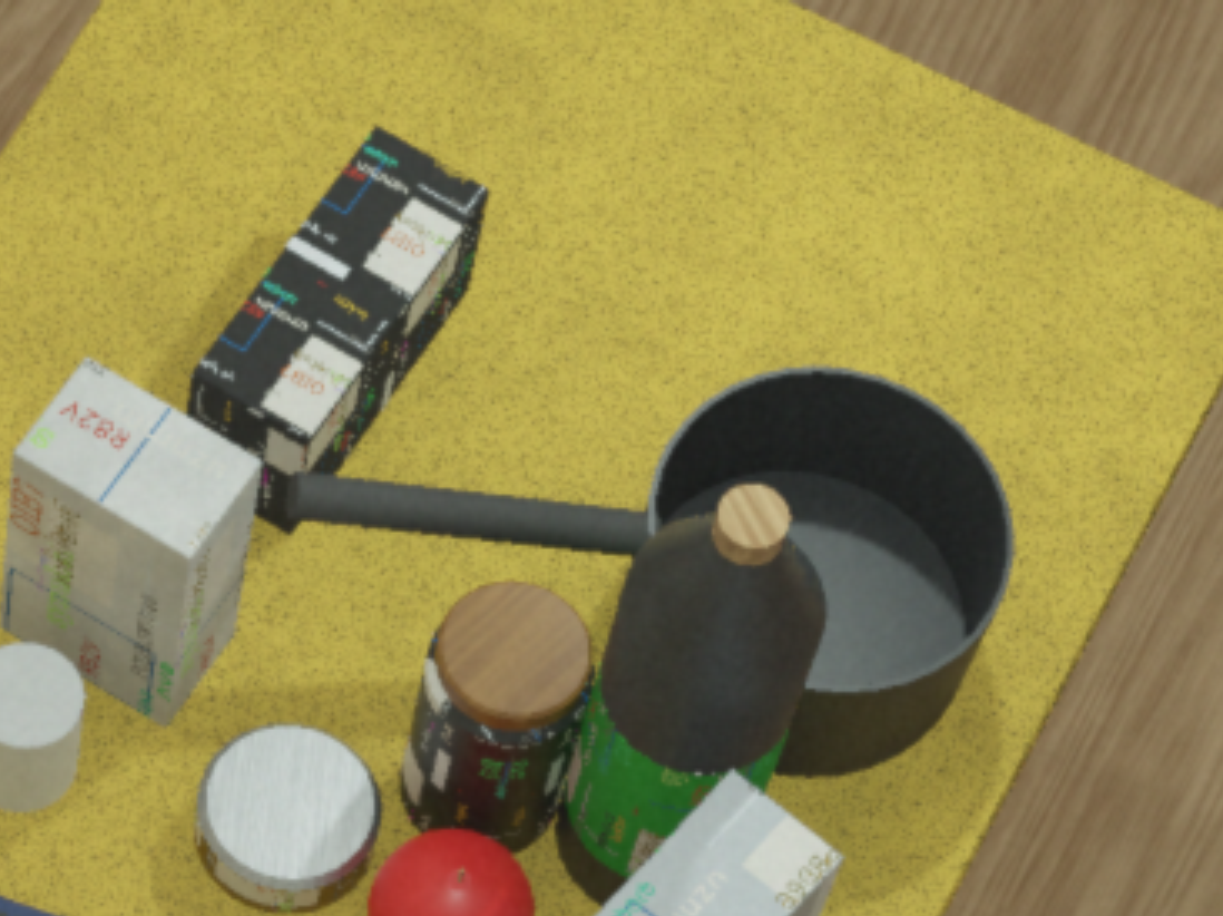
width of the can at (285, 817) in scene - 0.08 m.
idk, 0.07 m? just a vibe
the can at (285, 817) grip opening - 0.08 m.
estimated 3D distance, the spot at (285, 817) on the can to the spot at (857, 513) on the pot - 0.34 m.
